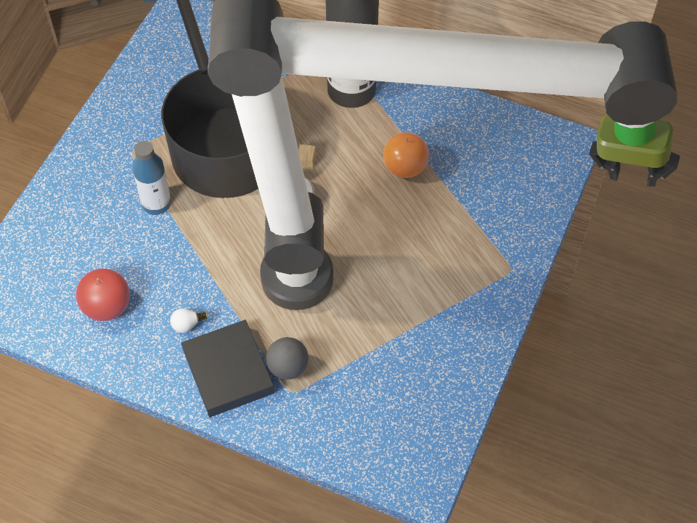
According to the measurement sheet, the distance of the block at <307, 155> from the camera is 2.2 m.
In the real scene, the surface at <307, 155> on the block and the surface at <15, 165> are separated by 1.26 m, point to point.
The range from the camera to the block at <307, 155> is 2.2 m.
